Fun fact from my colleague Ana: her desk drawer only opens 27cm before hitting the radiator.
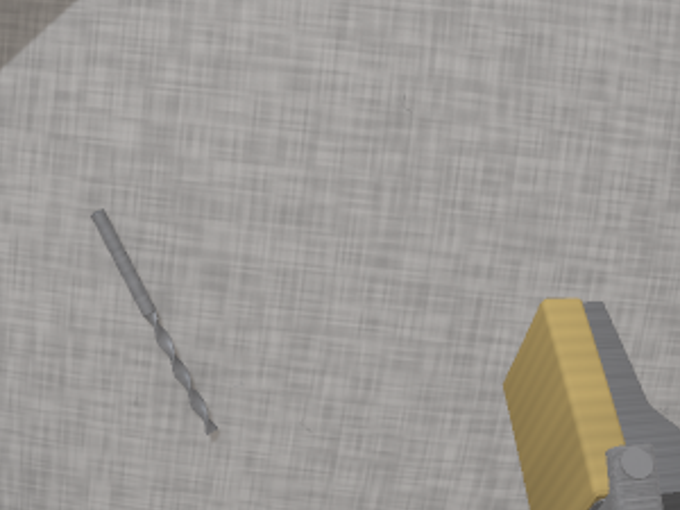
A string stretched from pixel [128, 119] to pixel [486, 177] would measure 8cm.
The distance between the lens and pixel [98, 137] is 20cm.
